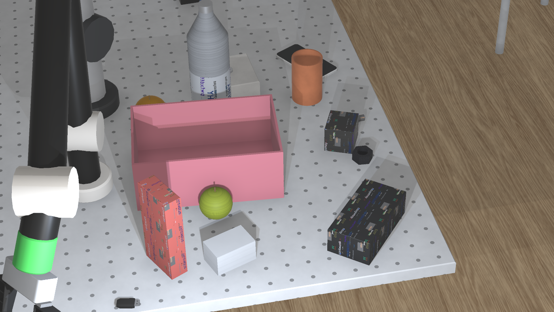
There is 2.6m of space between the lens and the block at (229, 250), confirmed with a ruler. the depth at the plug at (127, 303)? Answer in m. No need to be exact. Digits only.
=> 2.5
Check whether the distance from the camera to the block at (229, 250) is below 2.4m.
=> No.
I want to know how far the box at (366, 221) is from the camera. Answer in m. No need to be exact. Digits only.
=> 2.7
